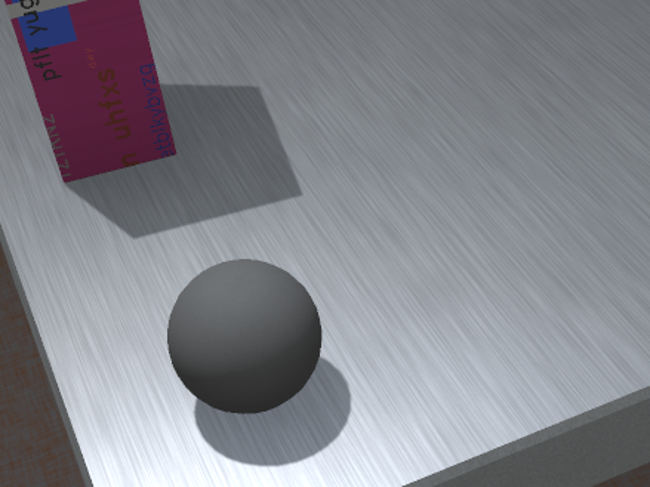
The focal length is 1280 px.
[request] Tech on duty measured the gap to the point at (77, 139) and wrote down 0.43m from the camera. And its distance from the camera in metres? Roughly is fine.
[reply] 0.43m.
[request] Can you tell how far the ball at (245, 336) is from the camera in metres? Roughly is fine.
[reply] 0.32m.
